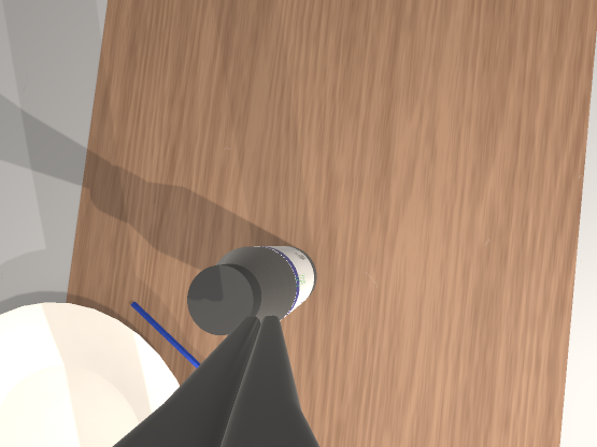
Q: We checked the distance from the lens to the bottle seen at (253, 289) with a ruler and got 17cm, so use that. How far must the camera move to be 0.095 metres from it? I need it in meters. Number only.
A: 0.075
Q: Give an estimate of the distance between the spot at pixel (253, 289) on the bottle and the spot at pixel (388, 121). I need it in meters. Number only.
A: 0.183
